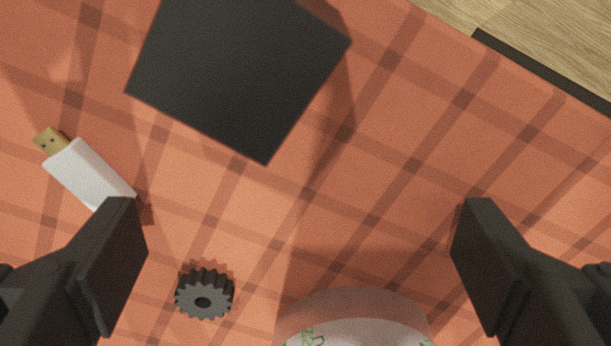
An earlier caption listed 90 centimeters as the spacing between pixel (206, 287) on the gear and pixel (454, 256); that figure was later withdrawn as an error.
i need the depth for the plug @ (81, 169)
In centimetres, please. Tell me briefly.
Estimated at 11.6 centimeters.
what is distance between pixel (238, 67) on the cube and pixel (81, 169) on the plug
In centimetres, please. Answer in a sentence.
The distance is about 7.1 centimeters.
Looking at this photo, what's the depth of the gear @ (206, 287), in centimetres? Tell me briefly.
Roughly 14.3 centimeters from the viewpoint.
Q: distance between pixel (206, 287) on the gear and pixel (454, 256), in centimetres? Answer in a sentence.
That's roughly 8.8 centimeters.
